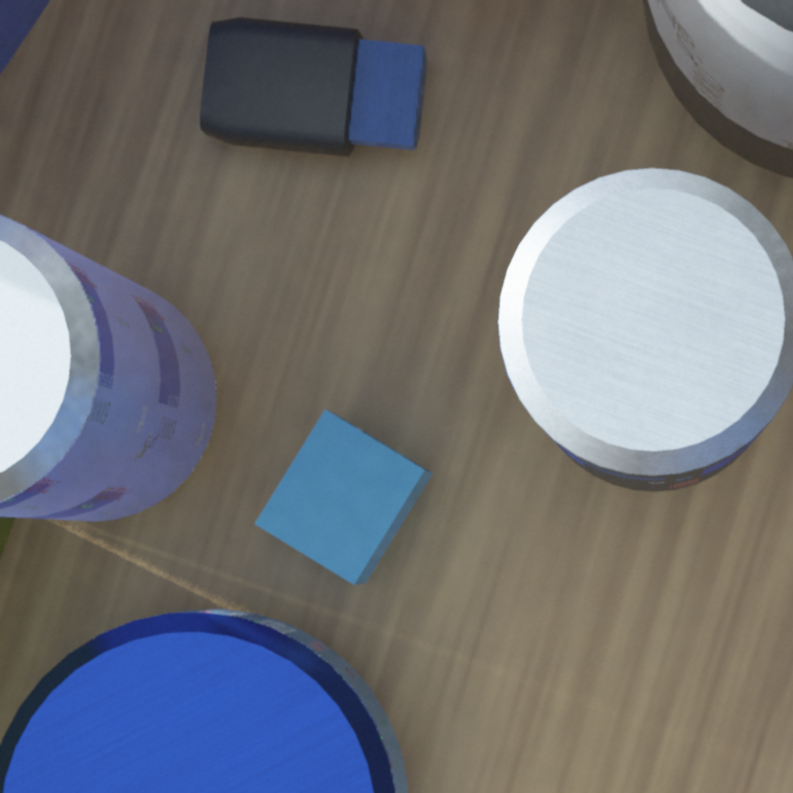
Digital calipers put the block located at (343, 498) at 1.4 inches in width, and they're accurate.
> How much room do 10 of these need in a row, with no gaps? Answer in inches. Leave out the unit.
14
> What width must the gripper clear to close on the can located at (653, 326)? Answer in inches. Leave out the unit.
2.8
